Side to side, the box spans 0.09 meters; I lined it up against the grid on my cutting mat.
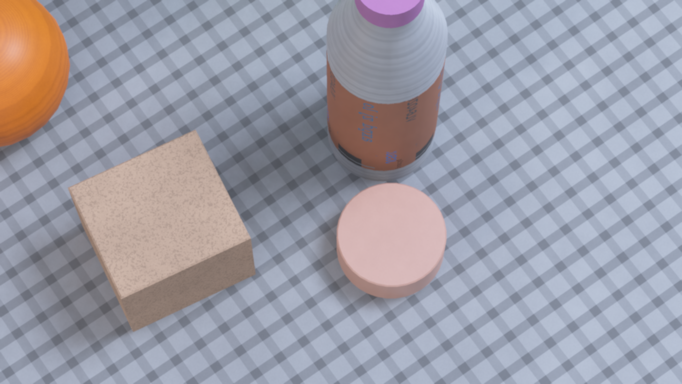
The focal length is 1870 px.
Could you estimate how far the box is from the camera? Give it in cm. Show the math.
Physical span ≈ 9.0 cm, as given
Opposite edges: (98, 260), (230, 198)
Span in pixels = √((230 - 98)² + (260 - 198)²) = 146 px
Distance from the camera = focal length × physical span / span in pixels = 1870 × 9.0 / 146 = 115.3 cm
